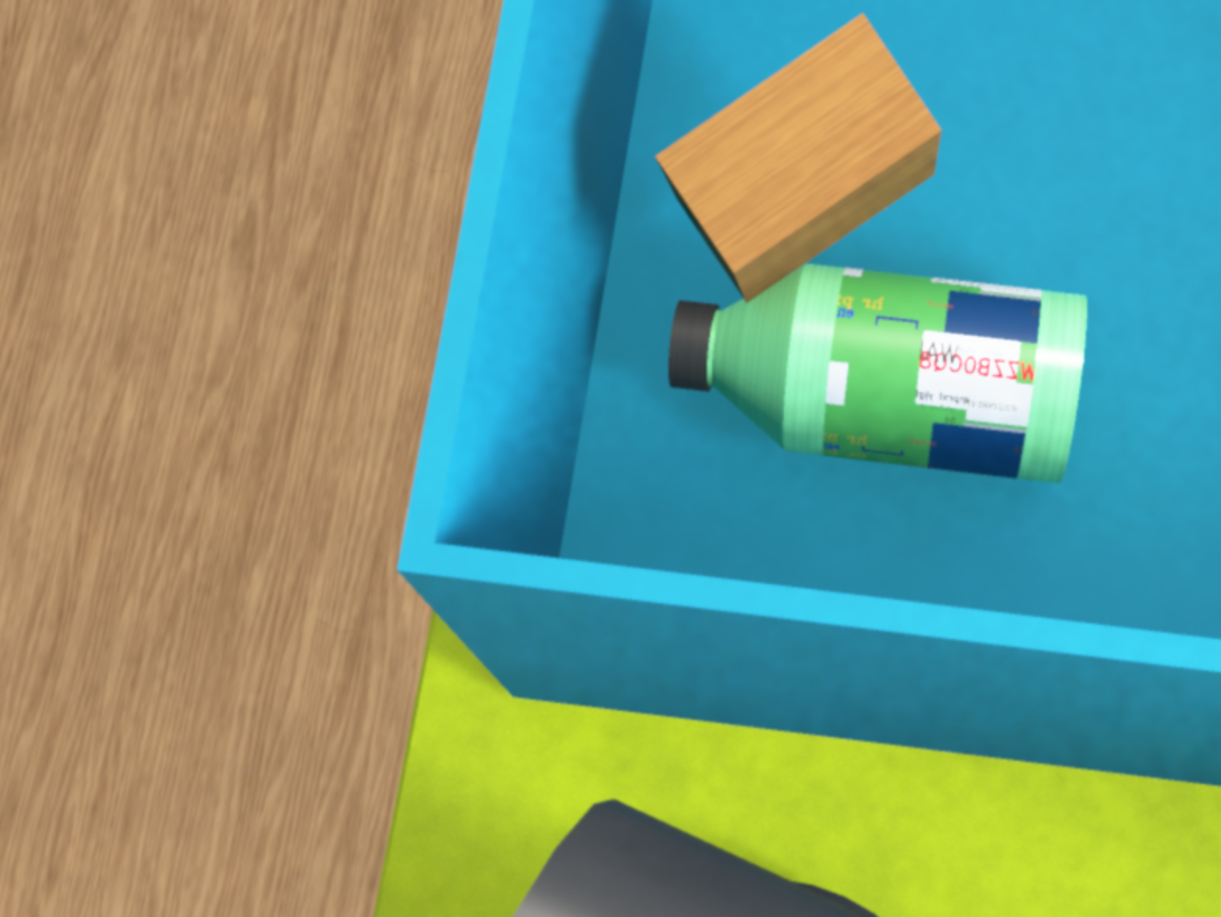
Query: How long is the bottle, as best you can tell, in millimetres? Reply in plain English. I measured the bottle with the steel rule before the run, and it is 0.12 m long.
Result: 120 mm.
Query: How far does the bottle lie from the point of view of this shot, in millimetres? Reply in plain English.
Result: It's 533 mm away.
